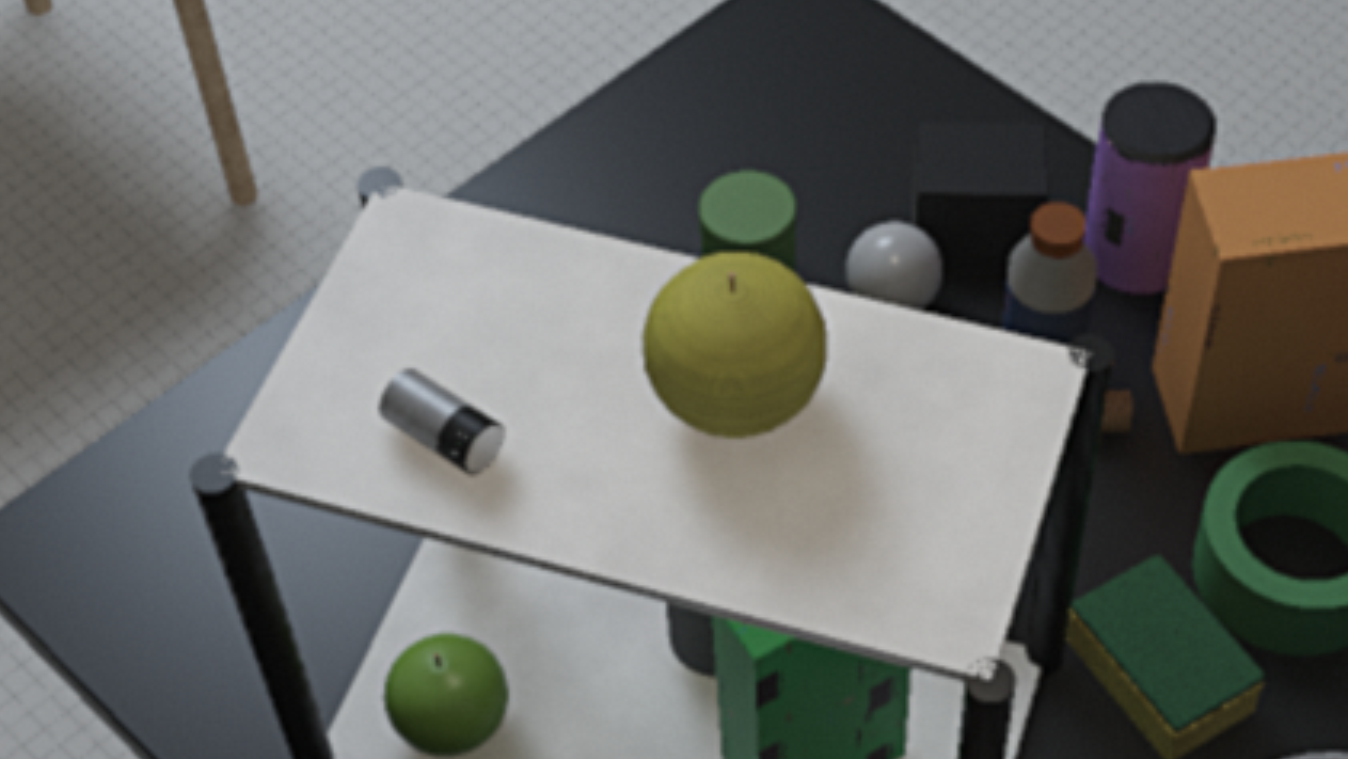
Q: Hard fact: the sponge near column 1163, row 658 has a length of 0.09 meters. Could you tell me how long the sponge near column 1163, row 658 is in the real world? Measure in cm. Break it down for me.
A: True size: about 9.0 cm (as stated)
Answer: 9.0 cm
